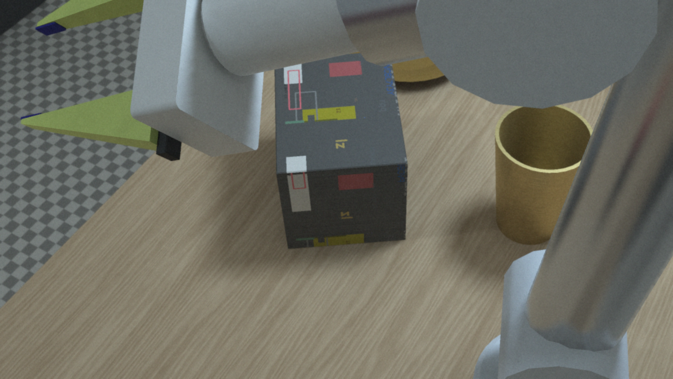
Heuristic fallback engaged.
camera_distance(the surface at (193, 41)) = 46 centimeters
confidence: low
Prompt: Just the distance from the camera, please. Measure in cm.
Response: ~34.4 centimetres.

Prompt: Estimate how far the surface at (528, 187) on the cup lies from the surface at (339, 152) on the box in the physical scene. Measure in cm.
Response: ~14.9 centimetres.

